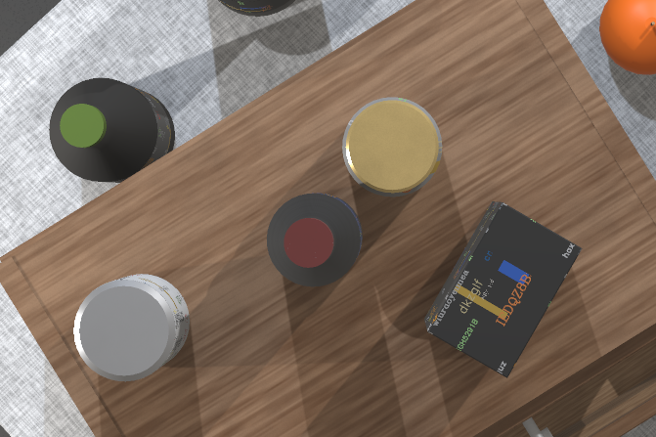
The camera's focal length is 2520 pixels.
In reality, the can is 0.06m wide.
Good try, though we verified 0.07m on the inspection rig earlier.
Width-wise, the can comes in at 0.07m.
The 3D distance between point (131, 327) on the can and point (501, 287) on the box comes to 0.26m.
